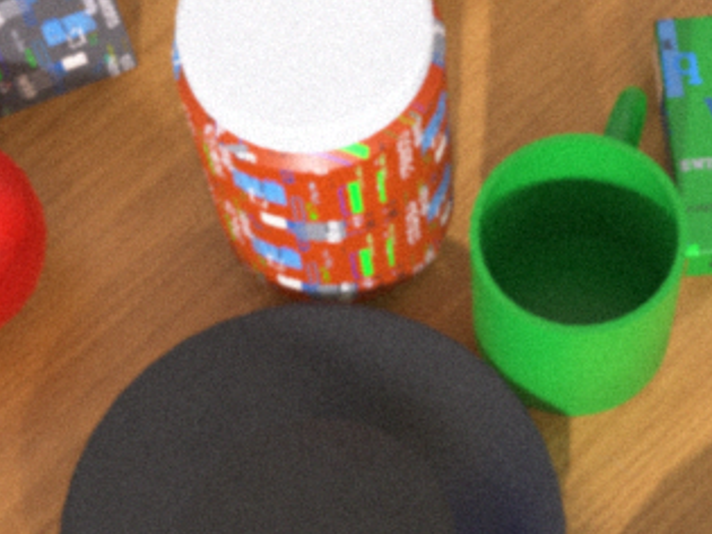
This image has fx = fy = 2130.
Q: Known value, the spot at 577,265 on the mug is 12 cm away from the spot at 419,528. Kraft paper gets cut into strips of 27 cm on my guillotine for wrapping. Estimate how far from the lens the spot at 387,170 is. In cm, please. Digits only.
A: 72
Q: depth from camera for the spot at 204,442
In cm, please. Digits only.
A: 80
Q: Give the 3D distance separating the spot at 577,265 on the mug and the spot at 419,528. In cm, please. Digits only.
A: 12
